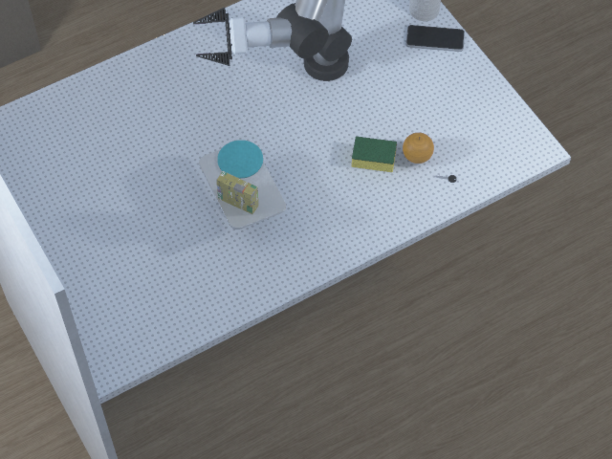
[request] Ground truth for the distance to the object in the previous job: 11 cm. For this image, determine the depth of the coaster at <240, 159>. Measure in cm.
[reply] About 308 cm
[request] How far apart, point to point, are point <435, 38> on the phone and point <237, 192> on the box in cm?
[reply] About 74 cm
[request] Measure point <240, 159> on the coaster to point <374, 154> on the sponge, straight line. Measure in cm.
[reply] About 31 cm
